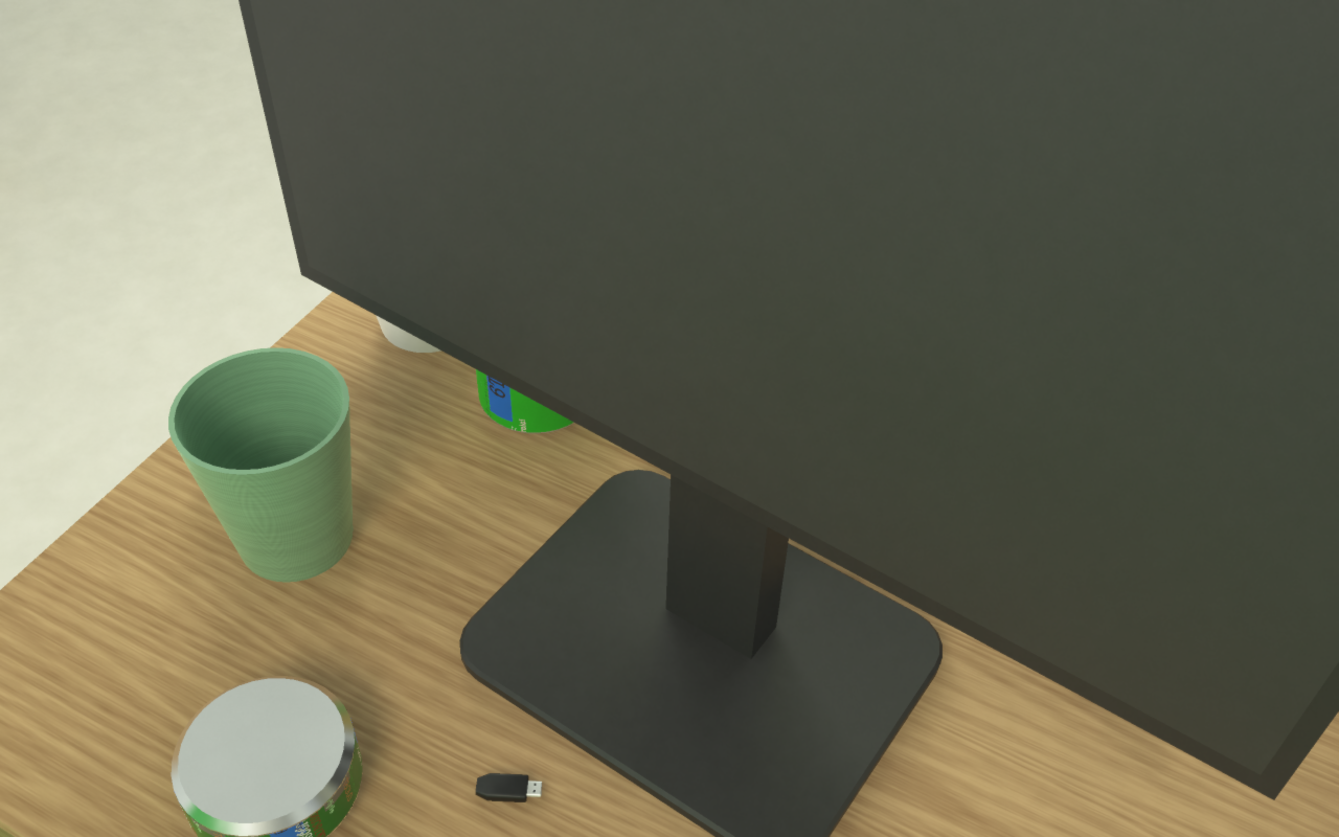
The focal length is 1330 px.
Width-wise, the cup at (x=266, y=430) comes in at 8 cm.
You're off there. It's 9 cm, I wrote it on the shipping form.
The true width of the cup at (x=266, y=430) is 9 cm.
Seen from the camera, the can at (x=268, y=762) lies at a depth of 68 cm.
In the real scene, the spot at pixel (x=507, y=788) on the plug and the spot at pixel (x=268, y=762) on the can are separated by 12 cm, point to point.
